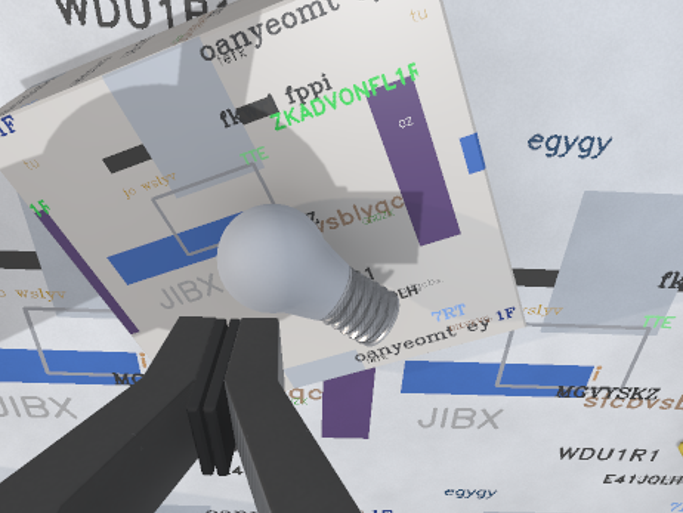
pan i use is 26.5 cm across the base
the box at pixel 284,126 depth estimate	13.6 cm
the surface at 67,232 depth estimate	15.4 cm
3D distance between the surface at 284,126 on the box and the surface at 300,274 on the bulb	3.6 cm
